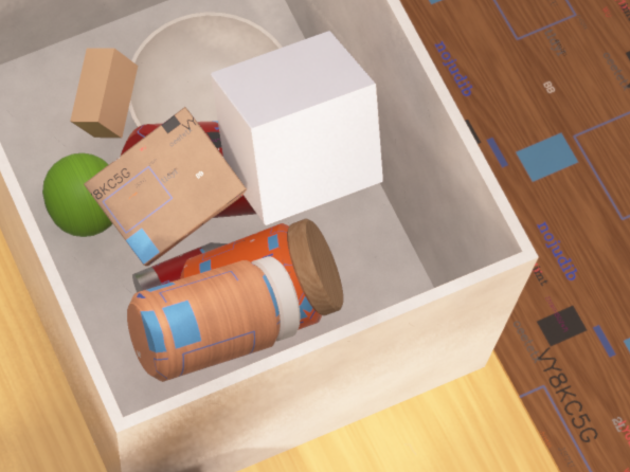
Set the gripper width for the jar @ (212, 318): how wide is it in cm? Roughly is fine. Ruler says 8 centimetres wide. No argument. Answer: 8 centimetres.
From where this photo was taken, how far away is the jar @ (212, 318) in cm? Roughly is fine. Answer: 154 centimetres.
